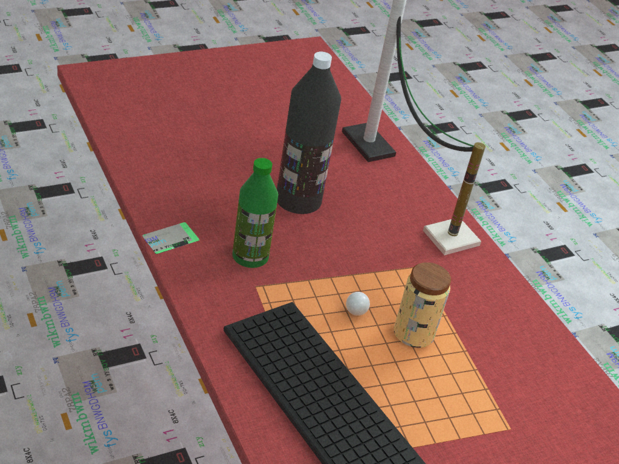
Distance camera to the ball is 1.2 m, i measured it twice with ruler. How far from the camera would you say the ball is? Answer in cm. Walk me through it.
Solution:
Distance from the camera = 120.0 cm (given)
There's nothing to calculate: the depth is 120.0 cm.
